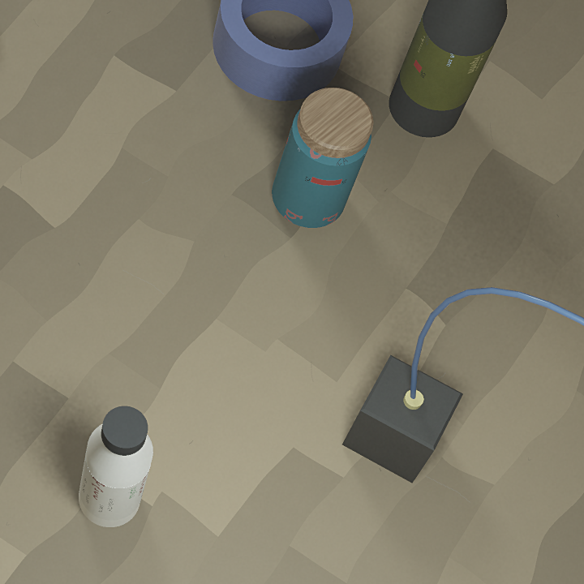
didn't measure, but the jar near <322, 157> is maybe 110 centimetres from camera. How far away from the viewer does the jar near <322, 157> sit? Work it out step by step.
Real size ≈ 5.8 cm
Edges: (286, 145), (360, 170)
Size in pixels = √((360 − 286)² + (170 − 145)²) = 78 px
Focal length ≈ 1660 px
Depth = focal length × real size / size in pixels = 1660 × 5.8 / 78 = 123.4 cm
